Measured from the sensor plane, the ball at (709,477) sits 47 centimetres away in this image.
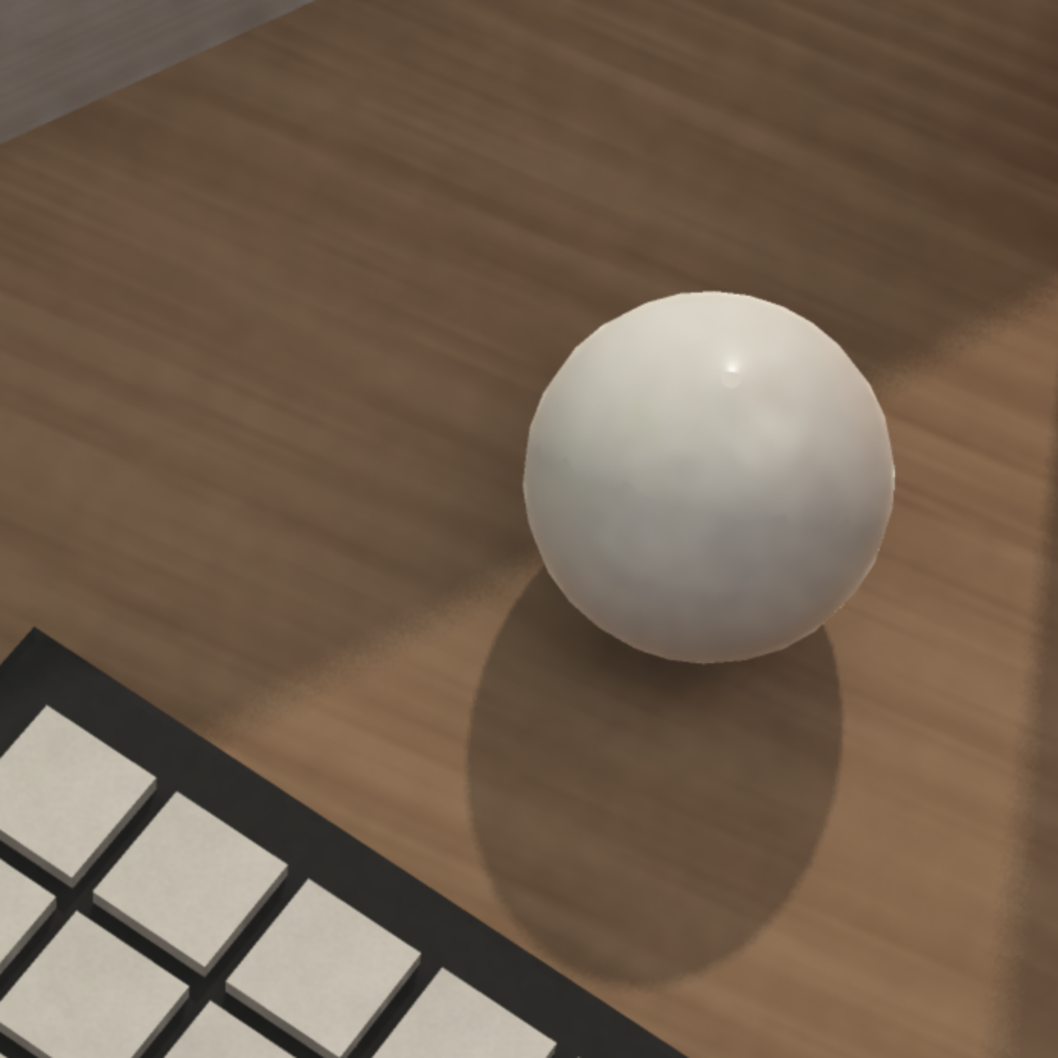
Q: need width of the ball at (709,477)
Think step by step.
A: Depth = 47.0 cm (given)
Endpoints: (534, 419), (883, 535)
Size in the image = √((883 − 534)² + (535 − 419)²) = 368 px
Focal length ≈ 3890 px
True size = depth × size in the image ÷ focal length = 47.0 × 368 ÷ 3890 = 4.4 cm
